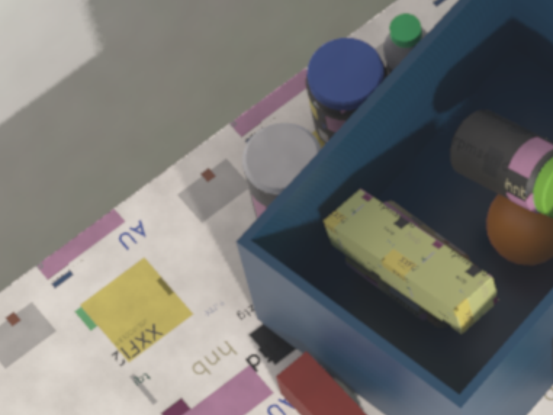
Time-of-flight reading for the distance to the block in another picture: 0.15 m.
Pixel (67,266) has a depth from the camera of 3.08 m.
